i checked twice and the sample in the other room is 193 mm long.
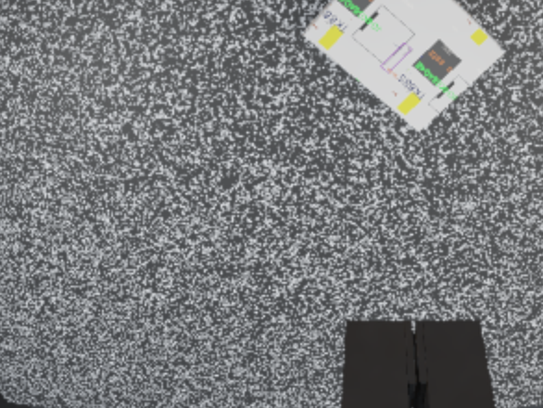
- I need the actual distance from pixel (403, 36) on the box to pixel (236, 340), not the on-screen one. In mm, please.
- 334 mm.
